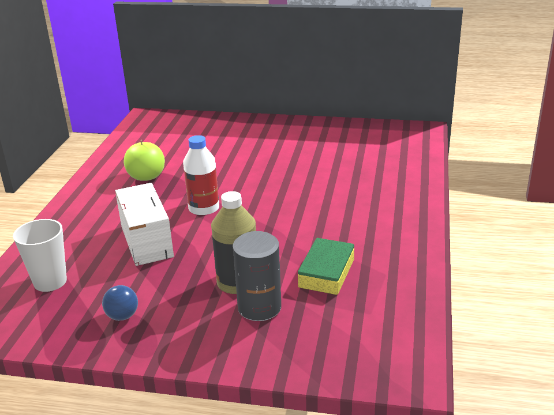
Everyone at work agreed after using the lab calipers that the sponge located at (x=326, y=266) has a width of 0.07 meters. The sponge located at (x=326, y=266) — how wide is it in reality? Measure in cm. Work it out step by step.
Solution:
Real size = 7.0 cm (your figure)
No estimate is needed, so the answer is 7.0 cm.
